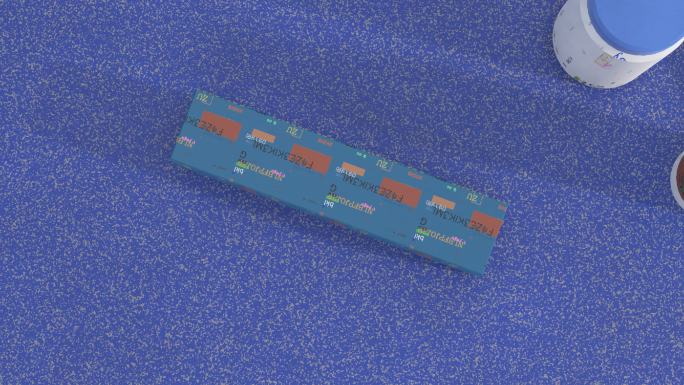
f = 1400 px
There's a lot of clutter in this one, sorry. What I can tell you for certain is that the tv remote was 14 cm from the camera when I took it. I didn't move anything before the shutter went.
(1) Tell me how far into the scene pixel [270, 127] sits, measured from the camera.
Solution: About 81 cm.
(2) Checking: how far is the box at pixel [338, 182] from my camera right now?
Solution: About 81 cm.
